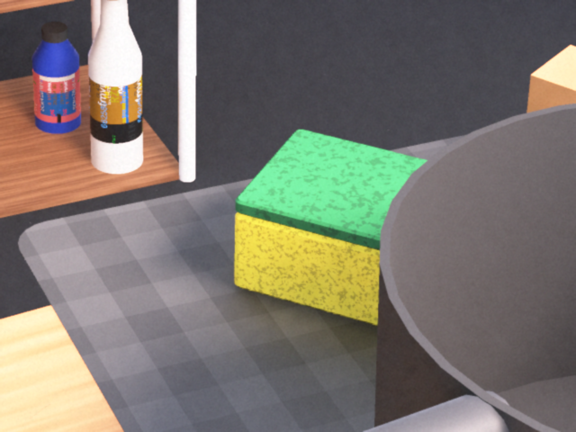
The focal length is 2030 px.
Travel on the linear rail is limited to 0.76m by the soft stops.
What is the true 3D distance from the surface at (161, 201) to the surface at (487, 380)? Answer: 0.18m.
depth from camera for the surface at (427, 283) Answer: 0.662m.
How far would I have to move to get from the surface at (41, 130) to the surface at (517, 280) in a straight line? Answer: 1.753m.
